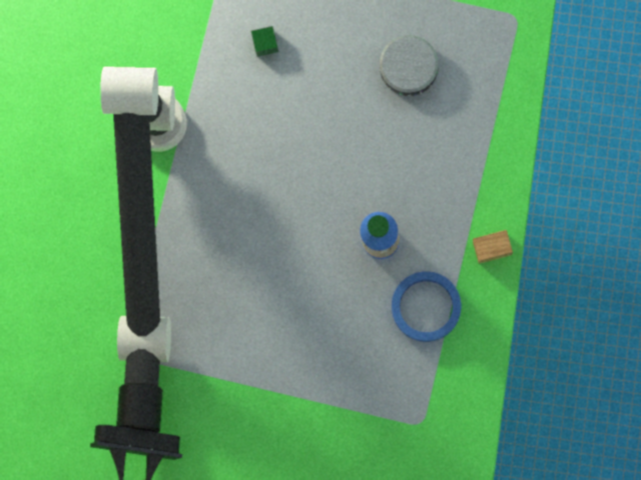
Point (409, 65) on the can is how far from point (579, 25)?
About 2.7 feet.
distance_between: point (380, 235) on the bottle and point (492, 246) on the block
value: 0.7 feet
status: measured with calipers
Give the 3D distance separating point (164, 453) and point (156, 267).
About 0.9 feet.
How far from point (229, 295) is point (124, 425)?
About 0.9 feet.
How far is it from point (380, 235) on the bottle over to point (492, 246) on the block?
0.7 feet.
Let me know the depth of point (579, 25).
About 13.9 feet.
